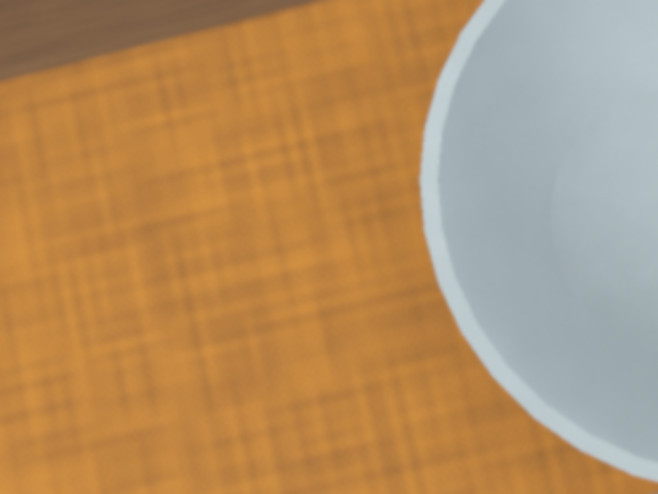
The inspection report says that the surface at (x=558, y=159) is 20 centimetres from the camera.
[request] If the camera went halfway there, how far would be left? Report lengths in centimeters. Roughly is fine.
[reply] 10 centimetres
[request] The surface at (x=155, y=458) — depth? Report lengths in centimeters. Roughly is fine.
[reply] 20 centimetres
